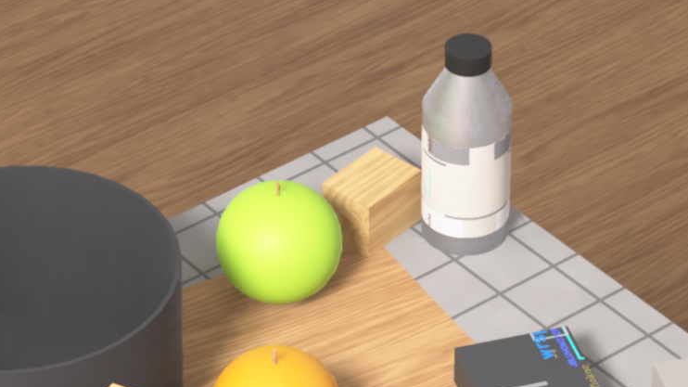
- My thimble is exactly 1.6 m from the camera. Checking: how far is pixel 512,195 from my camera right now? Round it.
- 3.5 m.
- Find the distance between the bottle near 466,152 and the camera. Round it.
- 2.1 m.
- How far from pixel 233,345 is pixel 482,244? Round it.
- 0.2 m.
